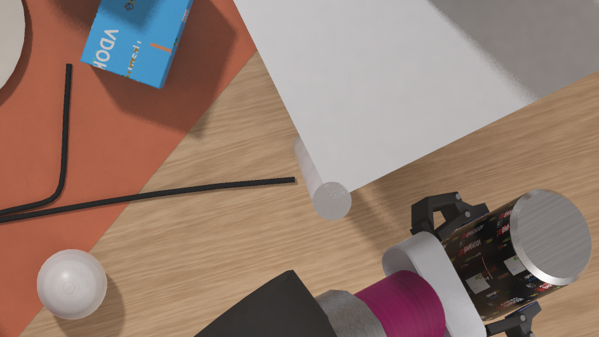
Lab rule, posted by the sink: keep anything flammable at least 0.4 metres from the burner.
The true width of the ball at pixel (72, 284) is 0.06 metres.
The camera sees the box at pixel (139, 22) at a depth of 1.77 metres.
